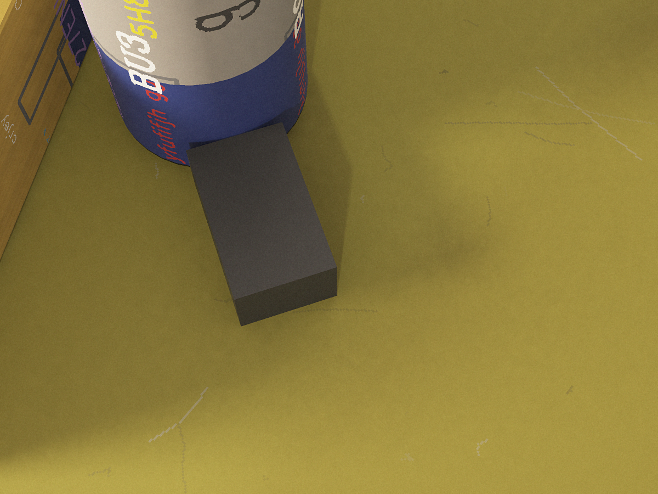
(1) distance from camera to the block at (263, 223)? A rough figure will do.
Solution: About 30 cm from the camera.
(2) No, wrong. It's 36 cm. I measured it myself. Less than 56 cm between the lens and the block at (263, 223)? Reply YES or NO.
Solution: YES.
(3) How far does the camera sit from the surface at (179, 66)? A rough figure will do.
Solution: The camera is 33 cm from the surface at (179, 66).
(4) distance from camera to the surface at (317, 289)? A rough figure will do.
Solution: 36 cm.
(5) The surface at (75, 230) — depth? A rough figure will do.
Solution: The camera is 39 cm from the surface at (75, 230).
